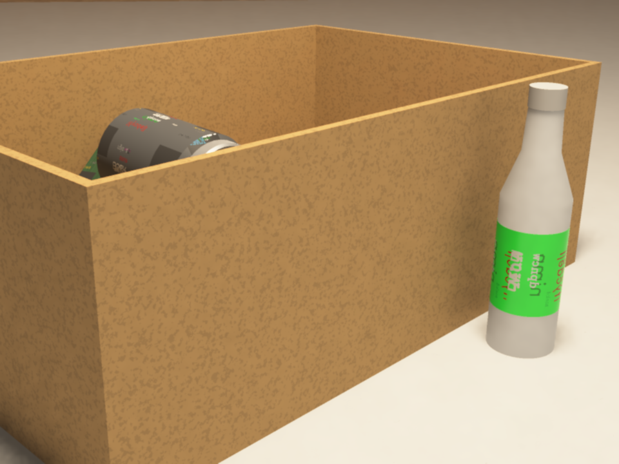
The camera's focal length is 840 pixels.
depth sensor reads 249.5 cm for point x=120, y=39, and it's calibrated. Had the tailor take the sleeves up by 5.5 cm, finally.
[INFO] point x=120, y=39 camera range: 249.5 cm.
